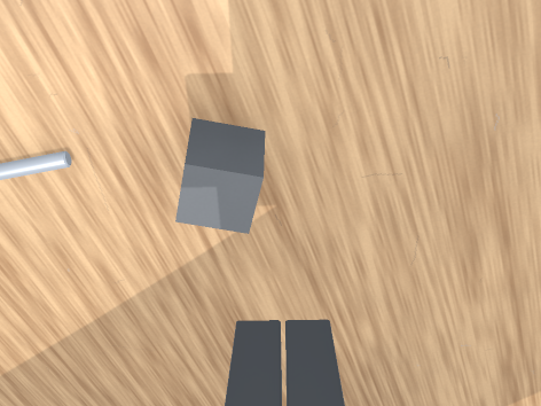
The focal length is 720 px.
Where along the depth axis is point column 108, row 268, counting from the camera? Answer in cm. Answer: approx. 23.2 cm
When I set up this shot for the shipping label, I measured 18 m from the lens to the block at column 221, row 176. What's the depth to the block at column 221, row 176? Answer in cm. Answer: It looks closer to 18 cm, so I'd double-check that 18 m.
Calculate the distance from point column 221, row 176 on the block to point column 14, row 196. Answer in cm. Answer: approx. 7.2 cm
